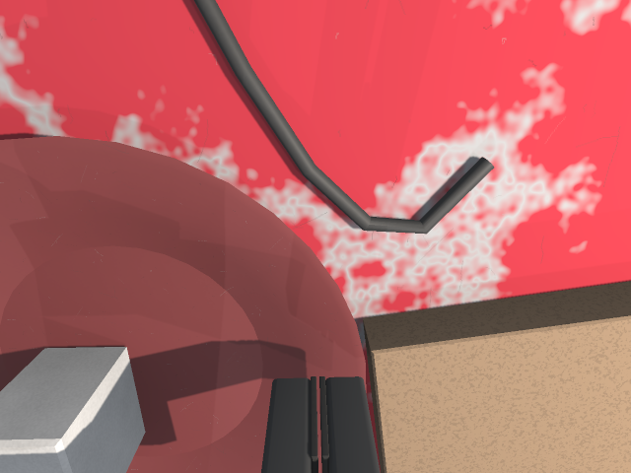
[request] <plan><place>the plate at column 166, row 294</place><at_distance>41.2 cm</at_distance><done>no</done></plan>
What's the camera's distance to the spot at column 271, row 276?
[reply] Approx. 12 cm.
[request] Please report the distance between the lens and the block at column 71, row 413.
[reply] Approx. 10.9 cm.
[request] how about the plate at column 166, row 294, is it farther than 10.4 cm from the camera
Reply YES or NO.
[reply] YES.
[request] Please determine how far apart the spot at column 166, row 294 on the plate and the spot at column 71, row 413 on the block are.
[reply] Approx. 4.3 cm.
